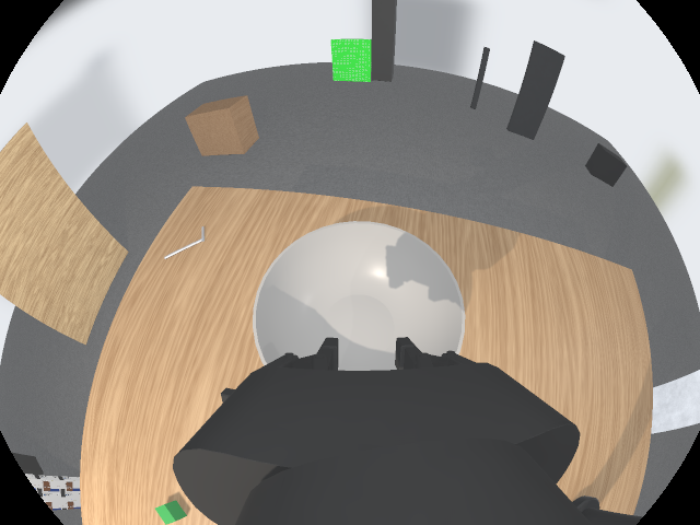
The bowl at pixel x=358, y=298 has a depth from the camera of 26.7 cm.
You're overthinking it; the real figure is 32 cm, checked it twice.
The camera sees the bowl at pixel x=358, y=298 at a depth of 32 cm.
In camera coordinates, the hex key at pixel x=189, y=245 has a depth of 37.9 cm.
